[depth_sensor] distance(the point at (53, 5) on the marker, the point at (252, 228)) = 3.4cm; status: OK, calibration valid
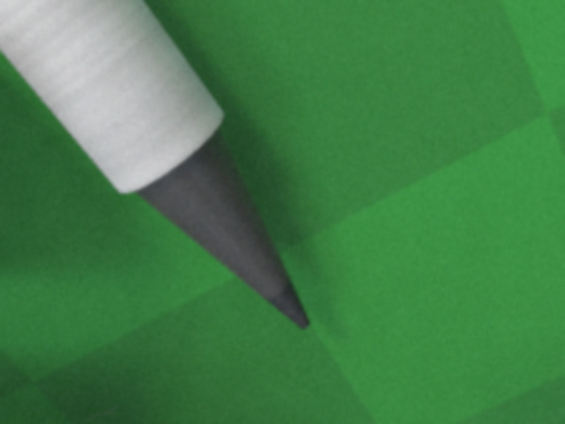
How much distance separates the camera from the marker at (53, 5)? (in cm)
About 7.5cm
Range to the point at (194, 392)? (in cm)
About 11.5cm
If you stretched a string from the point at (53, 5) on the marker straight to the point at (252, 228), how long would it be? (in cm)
3.4cm
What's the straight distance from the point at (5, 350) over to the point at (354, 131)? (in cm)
About 6.3cm
